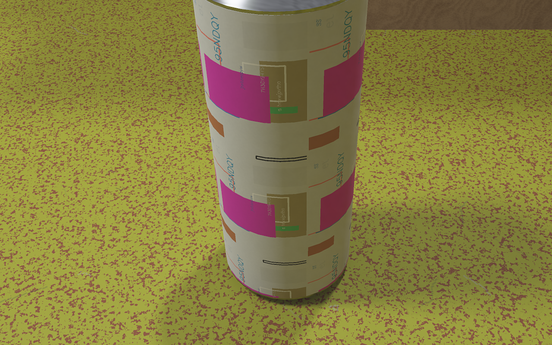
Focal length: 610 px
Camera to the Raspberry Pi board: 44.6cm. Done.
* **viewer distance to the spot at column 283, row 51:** 16.9cm
